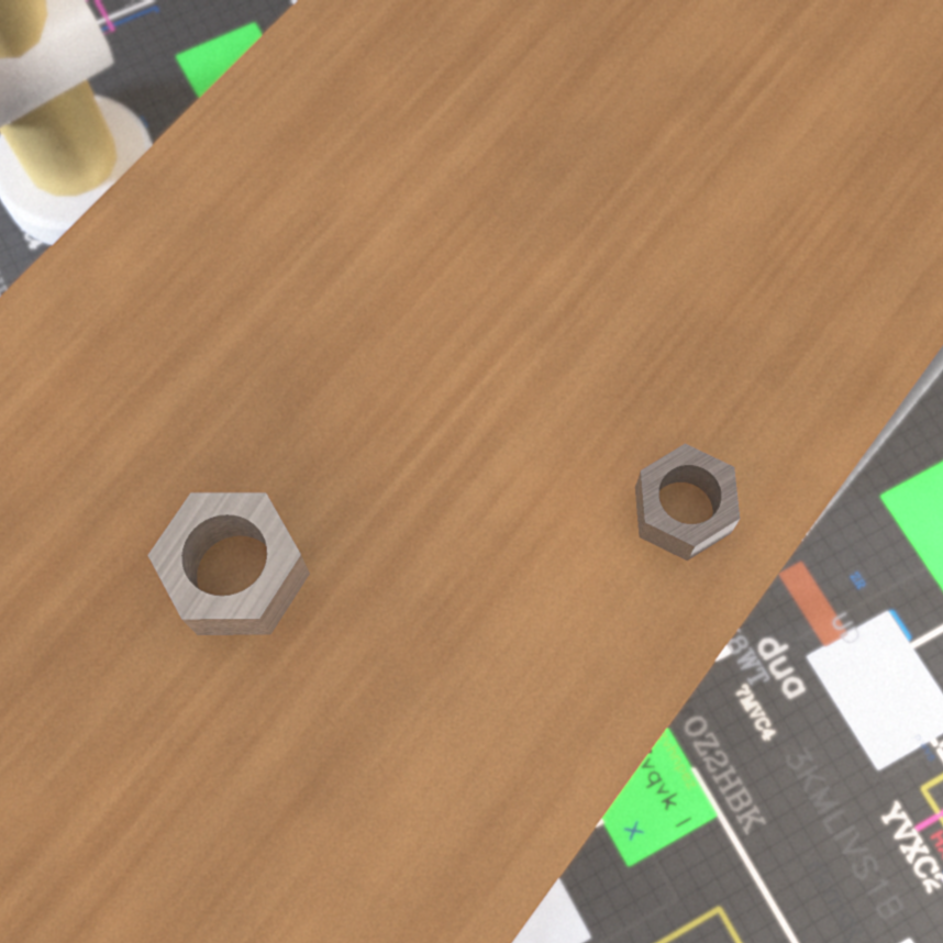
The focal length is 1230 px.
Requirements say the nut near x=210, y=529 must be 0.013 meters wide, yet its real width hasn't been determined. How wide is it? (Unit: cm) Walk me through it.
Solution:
Distance ≈ 23.8 cm
Edges: (170, 596), (288, 533)
Size in the image = sqrt((288 - 170)^2 + (596 - 533)^2) = 134 px
True size = distance * size in the image / focal length = 23.8 * 134 / 1230 = 2.6 cm
